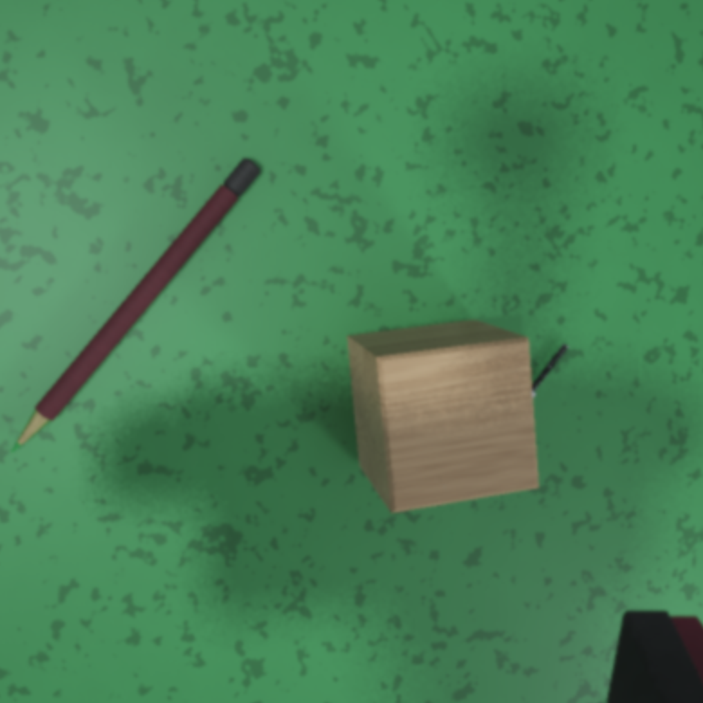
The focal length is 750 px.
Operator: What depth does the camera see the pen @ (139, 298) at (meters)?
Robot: Around 0.248 meters.
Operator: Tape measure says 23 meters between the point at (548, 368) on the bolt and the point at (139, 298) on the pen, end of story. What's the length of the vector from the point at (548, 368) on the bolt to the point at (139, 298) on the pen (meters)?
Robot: About 0.151 meters, going by the photo. Is 23 meters a typo?
